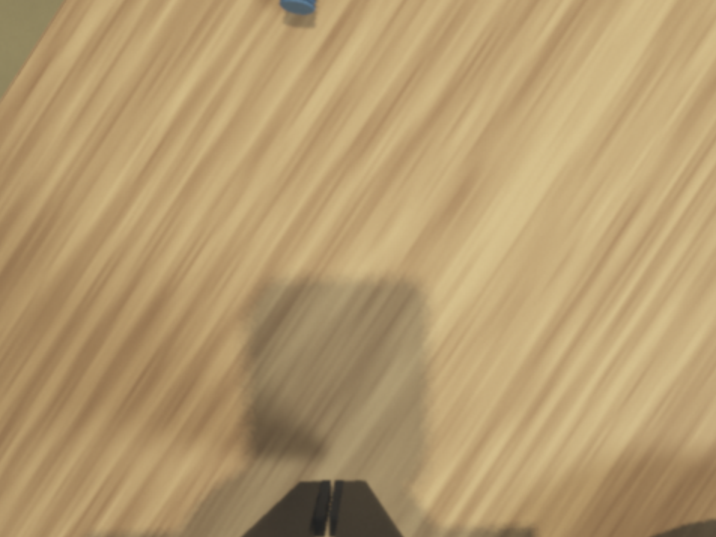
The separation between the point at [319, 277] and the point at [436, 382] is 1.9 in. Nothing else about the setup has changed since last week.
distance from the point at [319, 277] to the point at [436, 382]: 1.9 in
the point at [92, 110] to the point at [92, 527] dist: 5 in
